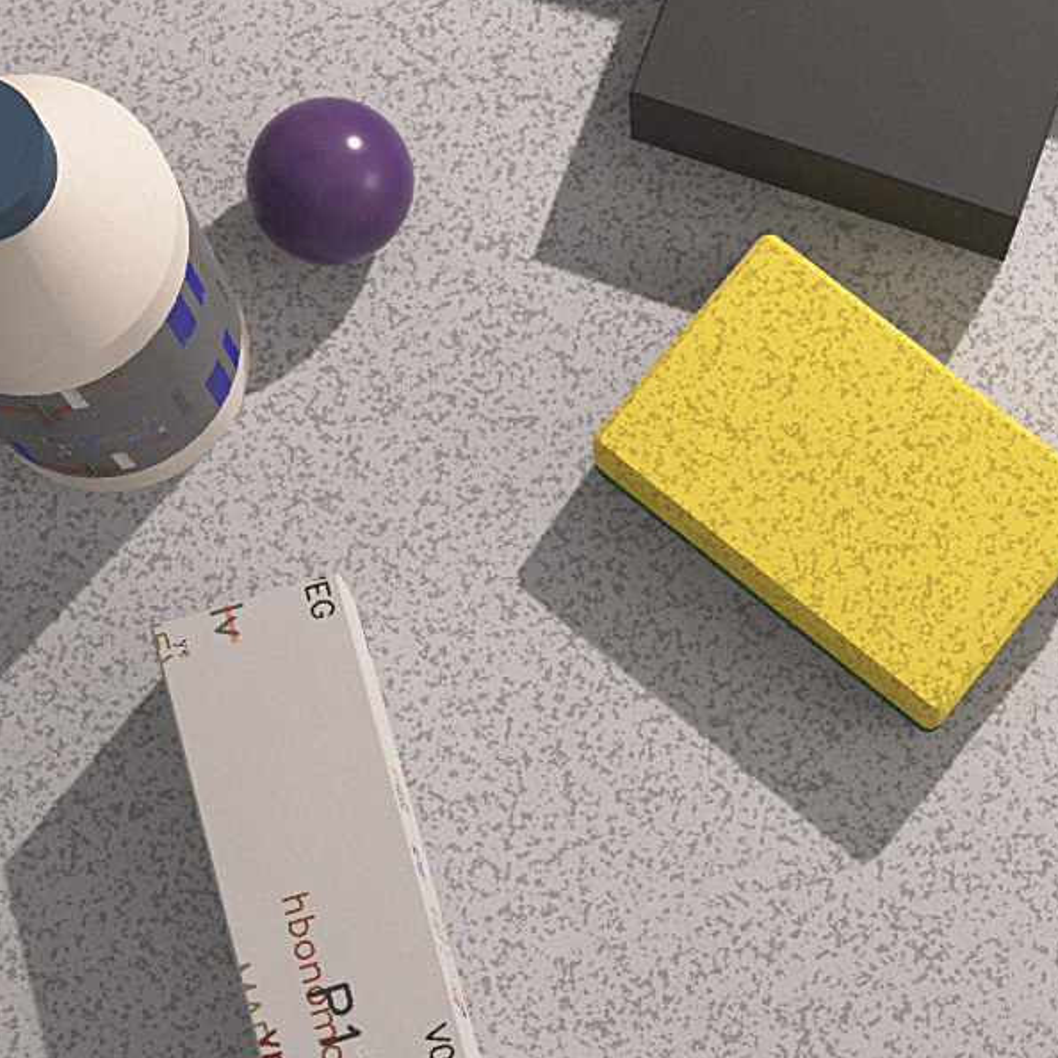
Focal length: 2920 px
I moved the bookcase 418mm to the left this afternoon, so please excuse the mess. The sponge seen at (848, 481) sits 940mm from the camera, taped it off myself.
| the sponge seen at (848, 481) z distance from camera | 940mm |
